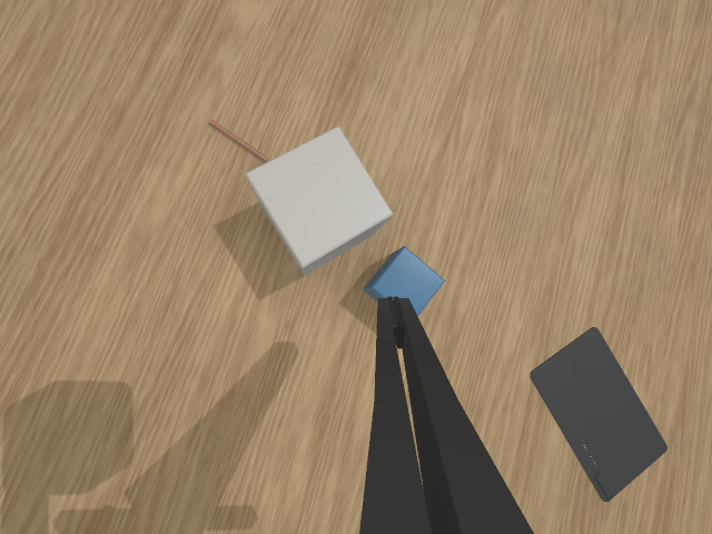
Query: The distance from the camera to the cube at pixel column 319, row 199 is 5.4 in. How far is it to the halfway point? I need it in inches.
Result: 2.7 in
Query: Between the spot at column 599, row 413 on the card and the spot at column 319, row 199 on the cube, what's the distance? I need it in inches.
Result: 8.5 in
